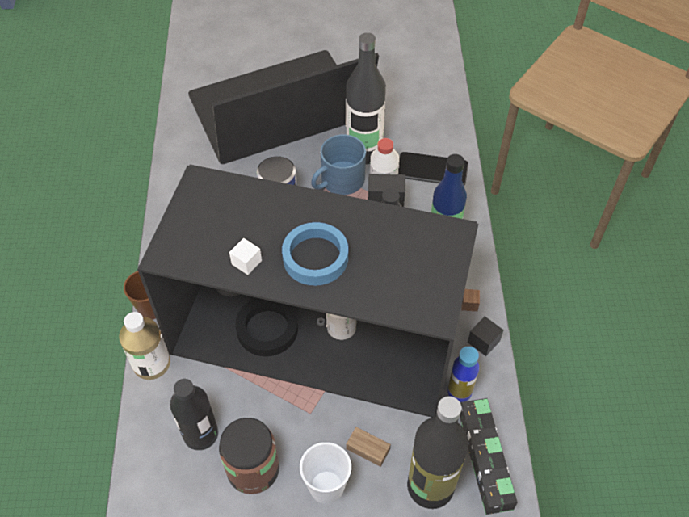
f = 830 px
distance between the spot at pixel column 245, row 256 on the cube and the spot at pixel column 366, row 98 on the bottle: 49.5 cm.
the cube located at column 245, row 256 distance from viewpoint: 121.4 cm.
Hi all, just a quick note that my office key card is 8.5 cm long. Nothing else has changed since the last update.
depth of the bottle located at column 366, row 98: 156.1 cm.
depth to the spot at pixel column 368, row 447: 134.2 cm.
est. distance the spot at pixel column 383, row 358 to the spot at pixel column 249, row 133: 53.5 cm.
